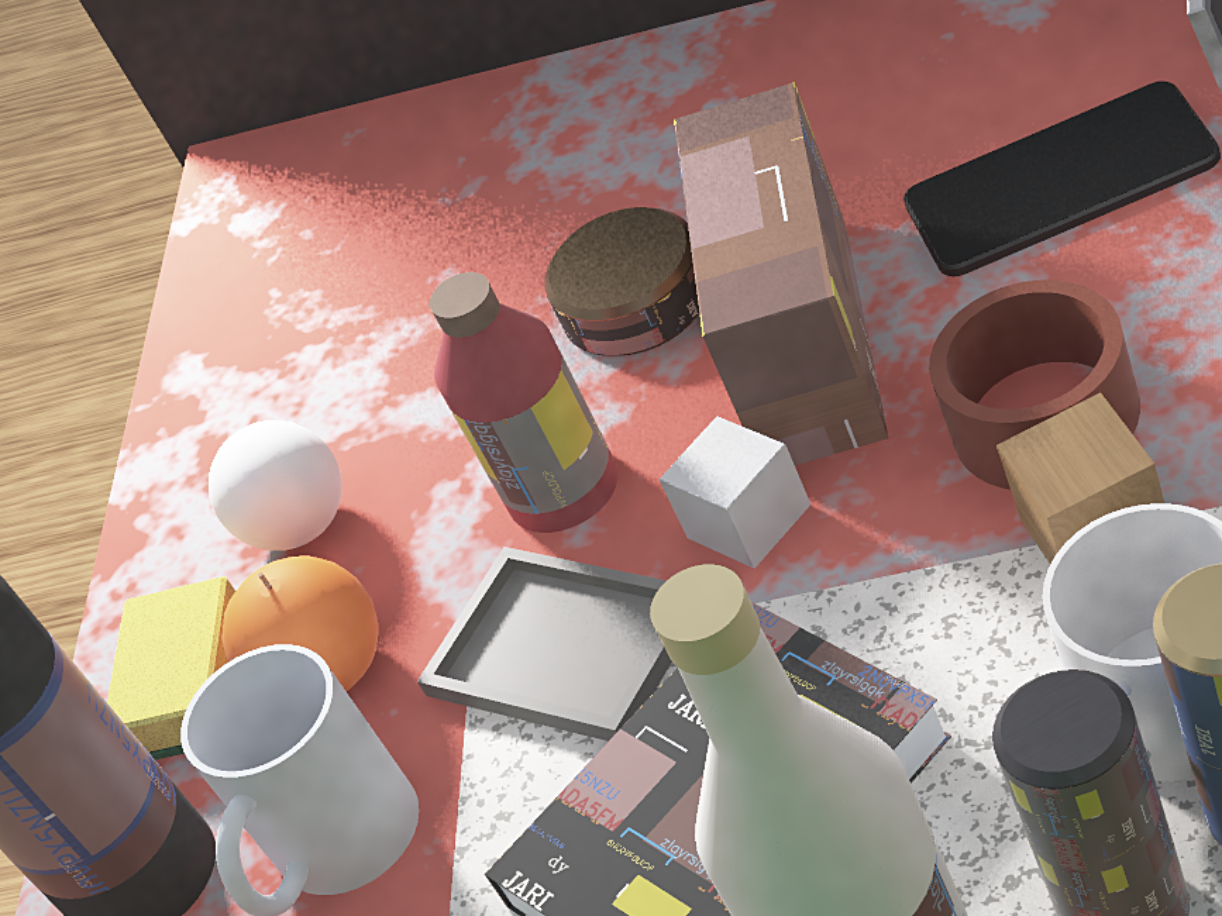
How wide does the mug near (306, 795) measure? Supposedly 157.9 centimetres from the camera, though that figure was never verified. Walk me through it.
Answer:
Depth ≈ 105.8 cm
Endpoints: (221, 798), (381, 742)
Apparent size = √((381 − 221)² + (798 − 742)²) = 170 px
Focal length ≈ 2410 px
Physical size = depth × apparent size ÷ focal length = 105.8 × 170 ÷ 2410 = 7.5 cm
